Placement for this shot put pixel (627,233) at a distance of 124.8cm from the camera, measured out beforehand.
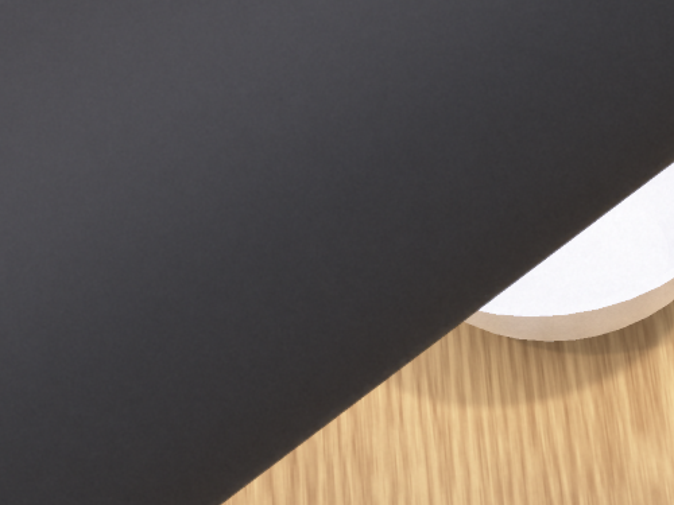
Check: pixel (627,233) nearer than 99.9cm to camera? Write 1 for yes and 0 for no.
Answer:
0
